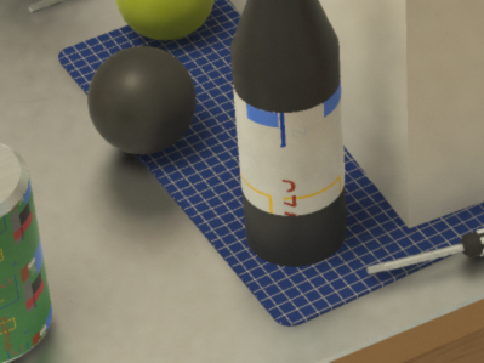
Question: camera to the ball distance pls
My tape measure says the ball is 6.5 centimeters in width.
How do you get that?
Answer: True size ≈ 6.5 cm (given)
Opposite edges: (104, 138), (179, 62)
Apparent size = √((179 − 104)² + (138 − 62)²) = 107 px
Focal length ≈ 1980 px
Distance = focal length × true size ÷ apparent size = 1980 × 6.5 ÷ 107 = 120.3 cm
